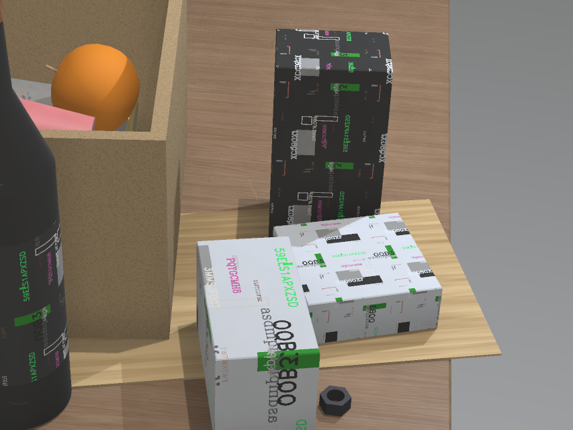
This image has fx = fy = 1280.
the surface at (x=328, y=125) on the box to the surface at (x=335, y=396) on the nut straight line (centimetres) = 22
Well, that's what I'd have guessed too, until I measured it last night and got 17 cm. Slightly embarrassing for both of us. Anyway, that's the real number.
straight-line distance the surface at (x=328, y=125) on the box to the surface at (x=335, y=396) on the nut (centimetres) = 17
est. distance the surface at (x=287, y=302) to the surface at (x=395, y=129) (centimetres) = 31
